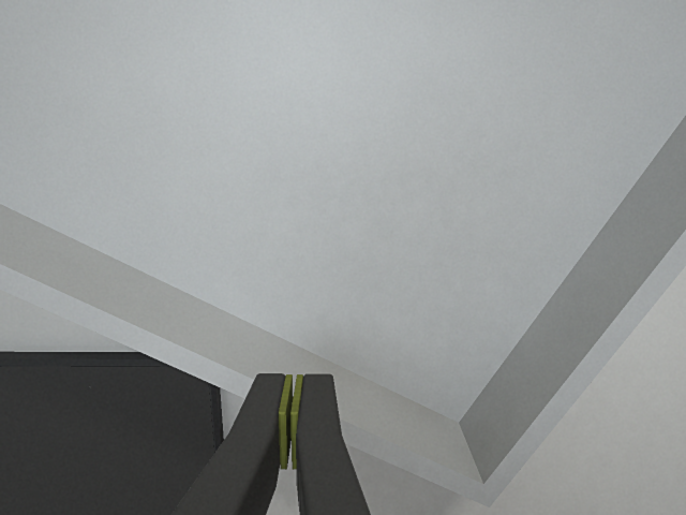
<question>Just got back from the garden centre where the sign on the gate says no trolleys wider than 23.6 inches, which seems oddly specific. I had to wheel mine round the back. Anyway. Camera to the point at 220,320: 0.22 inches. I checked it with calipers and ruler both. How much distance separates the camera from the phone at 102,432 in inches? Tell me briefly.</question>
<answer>Around 6.6 inches.</answer>
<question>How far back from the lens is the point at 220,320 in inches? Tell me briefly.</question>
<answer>That 0.22 inches doesn't fit this picture. I'd estimate 6 inches.</answer>
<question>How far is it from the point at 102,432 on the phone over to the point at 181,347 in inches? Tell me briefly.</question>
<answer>Around 2.7 inches, point to point.</answer>
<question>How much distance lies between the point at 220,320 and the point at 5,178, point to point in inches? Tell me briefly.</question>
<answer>The distance is about 3.2 inches.</answer>
